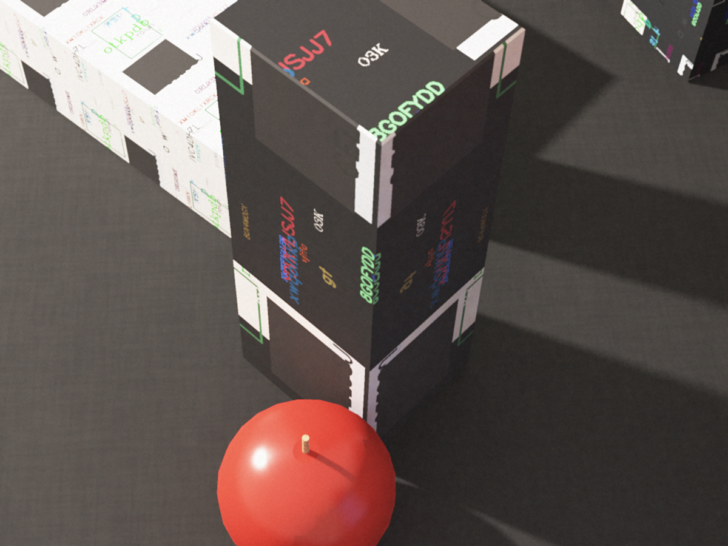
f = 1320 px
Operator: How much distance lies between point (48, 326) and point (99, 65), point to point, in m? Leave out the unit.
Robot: 0.119
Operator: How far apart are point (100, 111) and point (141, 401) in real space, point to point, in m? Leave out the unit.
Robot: 0.145
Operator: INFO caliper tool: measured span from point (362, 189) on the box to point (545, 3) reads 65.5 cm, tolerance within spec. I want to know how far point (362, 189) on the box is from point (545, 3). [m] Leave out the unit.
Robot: 0.655
